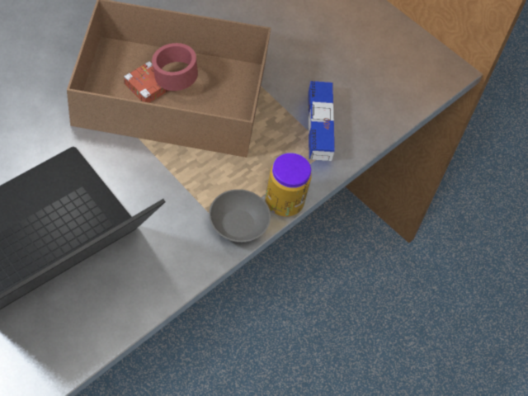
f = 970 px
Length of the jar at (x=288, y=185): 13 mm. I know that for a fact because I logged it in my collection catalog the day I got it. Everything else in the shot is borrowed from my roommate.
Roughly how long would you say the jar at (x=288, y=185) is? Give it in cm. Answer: That 13 mm doesn't fit this picture. I'd estimate 13 cm.
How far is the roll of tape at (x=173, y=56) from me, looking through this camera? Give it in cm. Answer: 210 cm.
